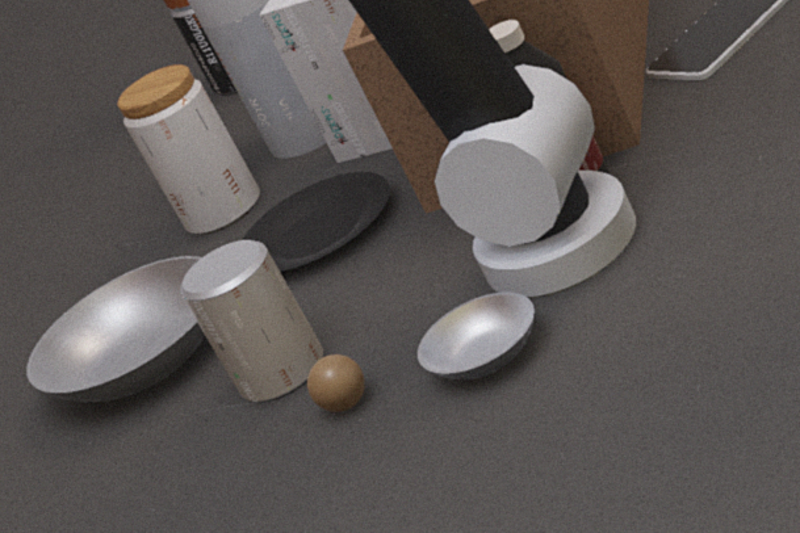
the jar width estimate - 8 centimetres
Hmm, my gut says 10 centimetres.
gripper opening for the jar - 8 centimetres
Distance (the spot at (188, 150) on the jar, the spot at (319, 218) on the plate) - 14 centimetres
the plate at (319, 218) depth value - 170 centimetres
